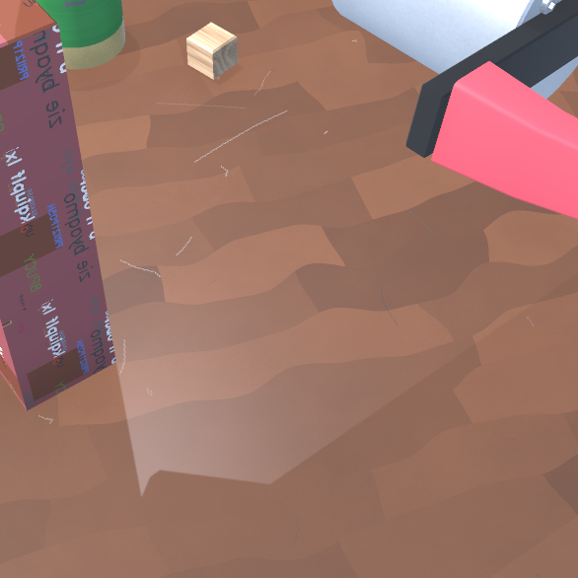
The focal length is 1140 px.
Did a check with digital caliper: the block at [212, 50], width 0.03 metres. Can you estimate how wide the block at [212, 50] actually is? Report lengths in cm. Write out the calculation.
Physical size ~ 3.0 cm (given)
Answer: 3.0 cm
